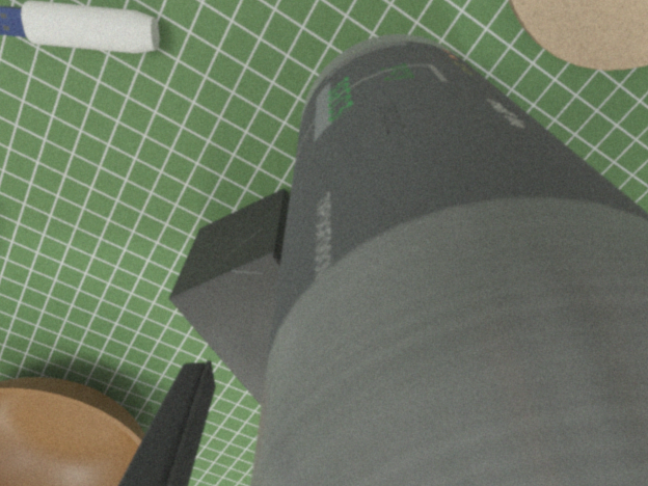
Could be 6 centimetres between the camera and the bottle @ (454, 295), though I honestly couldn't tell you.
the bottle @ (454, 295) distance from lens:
4 centimetres
